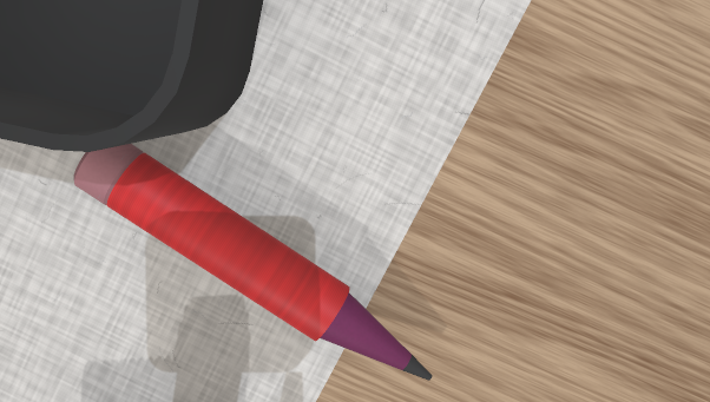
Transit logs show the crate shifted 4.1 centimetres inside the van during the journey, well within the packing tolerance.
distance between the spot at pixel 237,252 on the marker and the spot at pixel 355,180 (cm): 4
